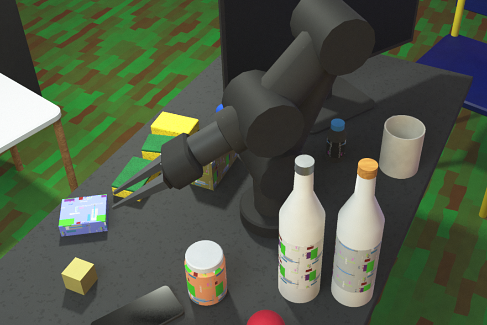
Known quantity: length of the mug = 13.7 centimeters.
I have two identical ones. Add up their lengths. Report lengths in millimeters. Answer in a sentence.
It works out to 274 mm.
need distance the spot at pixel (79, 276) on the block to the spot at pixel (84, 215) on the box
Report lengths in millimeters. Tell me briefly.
Straight line: 163 mm.
